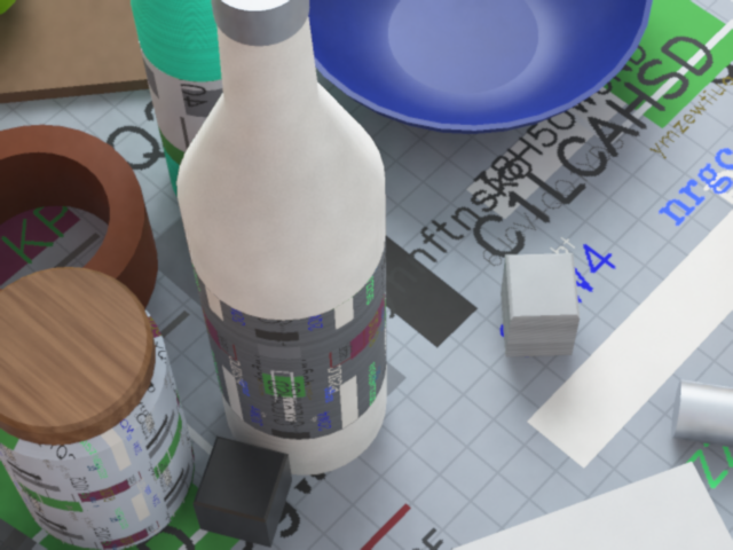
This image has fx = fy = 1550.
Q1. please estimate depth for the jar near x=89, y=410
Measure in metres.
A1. around 0.585 metres

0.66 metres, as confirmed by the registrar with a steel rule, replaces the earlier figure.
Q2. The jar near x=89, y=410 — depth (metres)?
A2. 0.66 metres

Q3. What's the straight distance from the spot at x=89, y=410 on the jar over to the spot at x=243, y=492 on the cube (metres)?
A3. around 0.121 metres

